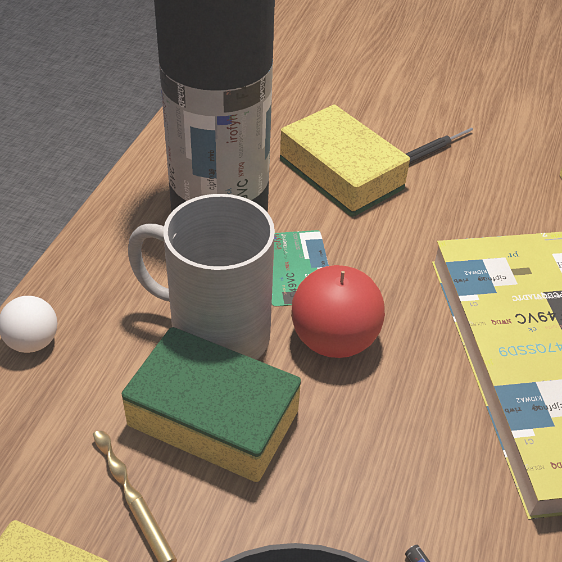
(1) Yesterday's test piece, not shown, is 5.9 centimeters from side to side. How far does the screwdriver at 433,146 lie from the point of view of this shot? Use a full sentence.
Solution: The camera is separated from the screwdriver at 433,146 by 80.3 centimeters.
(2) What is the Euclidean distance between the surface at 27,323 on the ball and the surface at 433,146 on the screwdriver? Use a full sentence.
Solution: Taking depth into account, the surface at 27,323 on the ball and the surface at 433,146 on the screwdriver are 42.7 centimeters apart.
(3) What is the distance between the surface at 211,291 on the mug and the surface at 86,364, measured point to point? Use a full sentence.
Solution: From the surface at 211,291 on the mug to the surface at 86,364 it is 13.2 centimeters.
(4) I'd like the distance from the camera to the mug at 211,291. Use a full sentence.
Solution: The mug at 211,291 sits 55.1 centimeters from the camera.
